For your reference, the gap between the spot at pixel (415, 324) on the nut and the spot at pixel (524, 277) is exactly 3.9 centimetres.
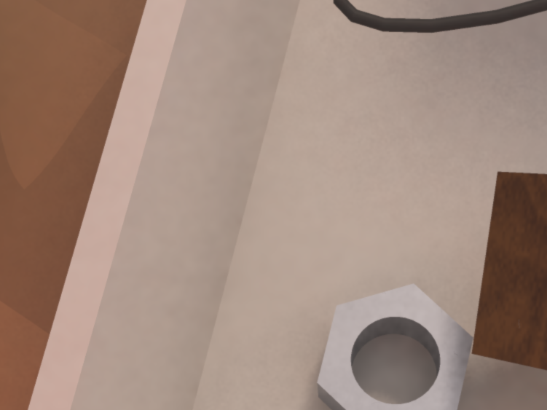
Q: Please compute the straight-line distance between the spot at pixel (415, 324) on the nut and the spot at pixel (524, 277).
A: 3.9 centimetres.
